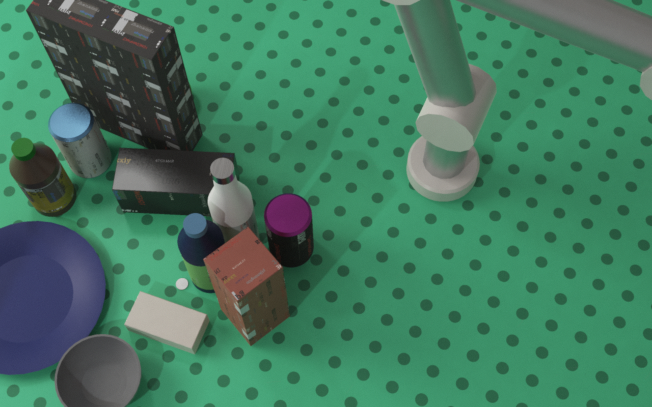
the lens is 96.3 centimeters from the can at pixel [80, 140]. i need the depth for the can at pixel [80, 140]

The depth is 96.3 centimeters.

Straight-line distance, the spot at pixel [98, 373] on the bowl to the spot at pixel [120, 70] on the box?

31.7 centimeters

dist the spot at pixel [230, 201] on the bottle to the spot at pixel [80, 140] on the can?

20 centimeters

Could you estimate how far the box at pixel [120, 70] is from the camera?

That's 90.6 centimeters.

